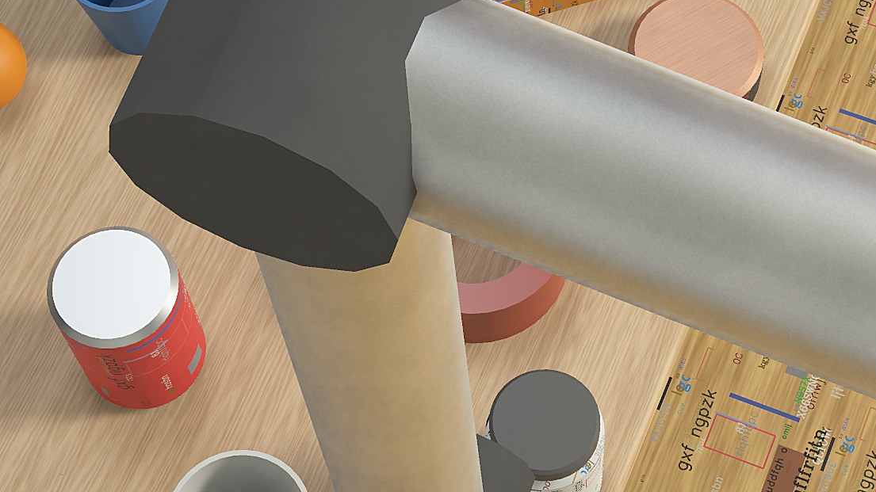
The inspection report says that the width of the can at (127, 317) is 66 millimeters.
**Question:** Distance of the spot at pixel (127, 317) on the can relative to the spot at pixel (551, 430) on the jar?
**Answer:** It comes to 226 millimeters.

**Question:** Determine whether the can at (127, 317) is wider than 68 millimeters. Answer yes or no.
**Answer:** no

